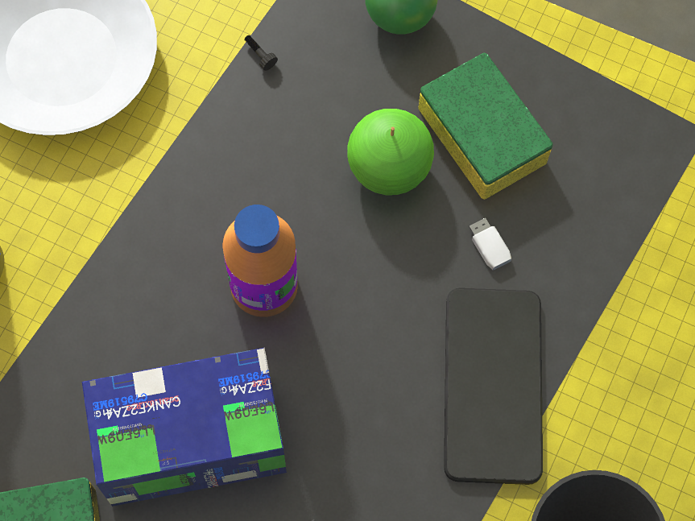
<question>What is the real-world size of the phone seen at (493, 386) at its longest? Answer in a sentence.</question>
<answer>I make the phone seen at (493, 386) about 14.3 cm.</answer>
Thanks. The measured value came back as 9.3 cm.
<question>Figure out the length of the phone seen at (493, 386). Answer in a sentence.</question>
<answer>It's 9.3 cm long.</answer>
